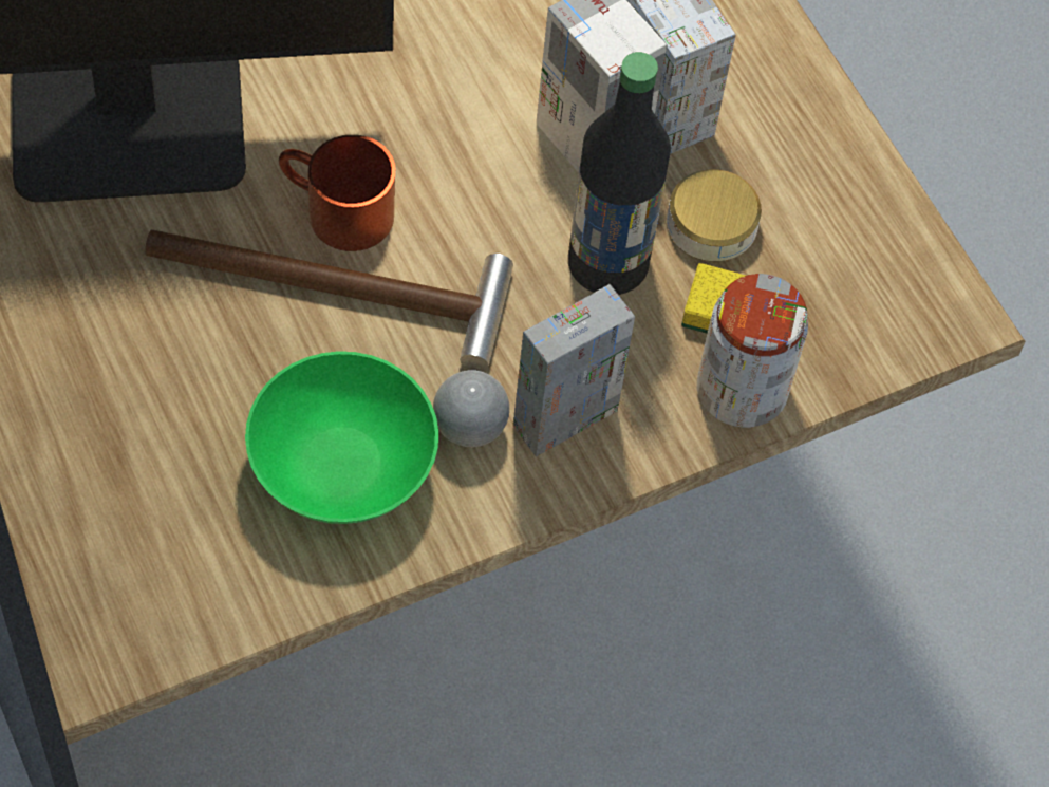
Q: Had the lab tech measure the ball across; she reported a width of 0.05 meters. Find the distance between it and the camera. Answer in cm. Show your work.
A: True size = 5.0 cm (as stated)
Opposite edges: (436, 417), (508, 399)
Apparent size = sqrt((508 - 436)**2 + (417 - 399)**2) = 74 px
Focal length ~ 2500 px
Depth = focal length * true size / apparent size = 2500 * 5.0 / 74 = 168.9 cm
